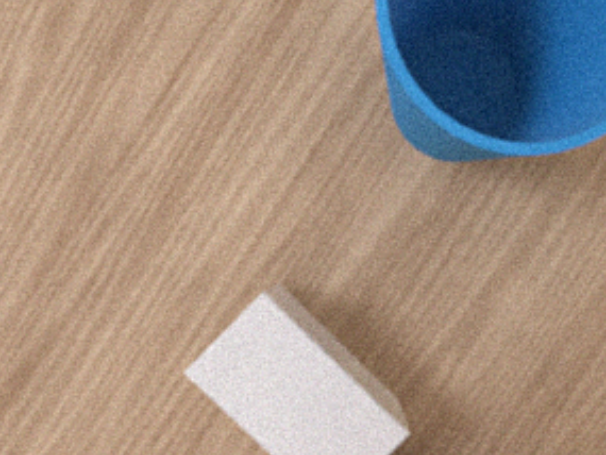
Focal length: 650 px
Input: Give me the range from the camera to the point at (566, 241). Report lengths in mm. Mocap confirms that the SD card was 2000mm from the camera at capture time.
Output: 270mm
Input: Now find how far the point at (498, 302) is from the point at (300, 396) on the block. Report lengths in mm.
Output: 102mm
